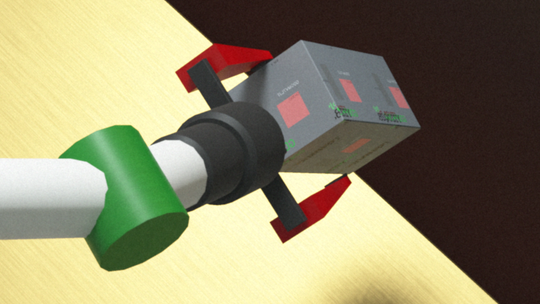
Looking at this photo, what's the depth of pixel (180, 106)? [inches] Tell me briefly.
Looks like 55.6 in.
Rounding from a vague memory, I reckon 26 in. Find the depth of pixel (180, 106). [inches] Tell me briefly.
About 55.6 in from the camera.
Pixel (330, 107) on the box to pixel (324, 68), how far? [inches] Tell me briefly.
Around 1.3 in, point to point.
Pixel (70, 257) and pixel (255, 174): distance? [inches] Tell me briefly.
roughly 19.2 in
